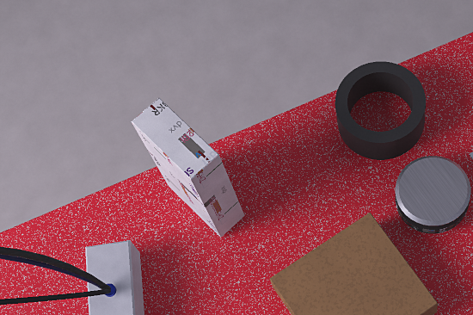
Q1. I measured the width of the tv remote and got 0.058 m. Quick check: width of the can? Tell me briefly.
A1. In reality, the can is 0.083 m wide.

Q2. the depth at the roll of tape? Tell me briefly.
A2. The roll of tape is at a depth of 1.169 m.

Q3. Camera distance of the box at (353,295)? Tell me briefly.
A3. The distance between the lens and the box at (353,295) is 1.065 m.

